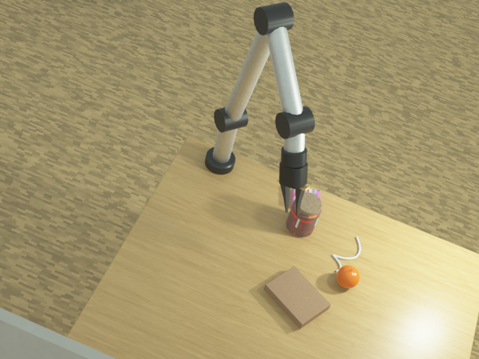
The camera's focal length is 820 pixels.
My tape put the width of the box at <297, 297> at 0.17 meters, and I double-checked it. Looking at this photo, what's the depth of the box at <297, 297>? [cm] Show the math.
True size = 17.0 cm (your figure)
Endpoints: (278, 276), (316, 317)
Size in the image = sqrt((316 - 278)**2 + (317 - 276)**2) = 56 px
Depth = focal length * true size / size in the image = 820 * 17.0 / 56 = 248.9 cm
